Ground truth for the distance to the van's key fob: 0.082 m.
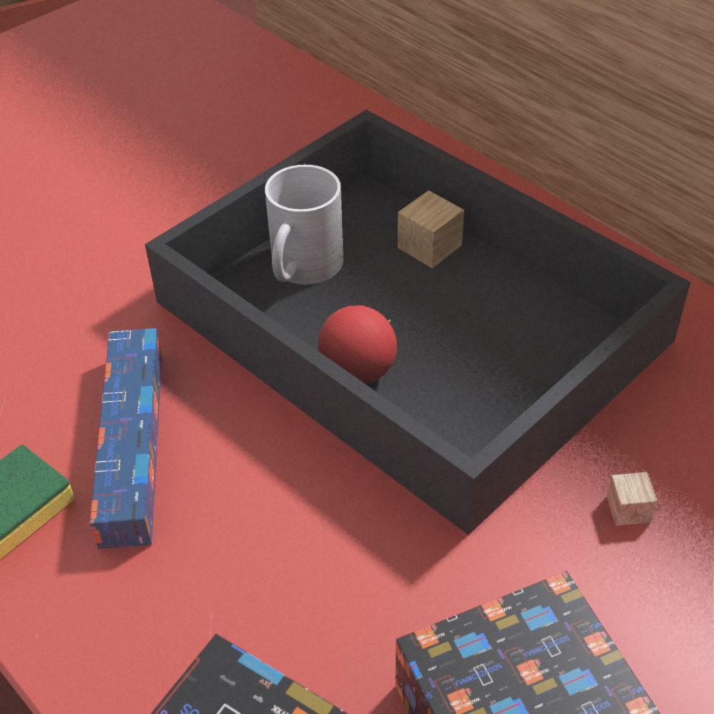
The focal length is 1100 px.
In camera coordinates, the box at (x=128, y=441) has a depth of 0.912 m.
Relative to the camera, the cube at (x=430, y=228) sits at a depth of 1.073 m.
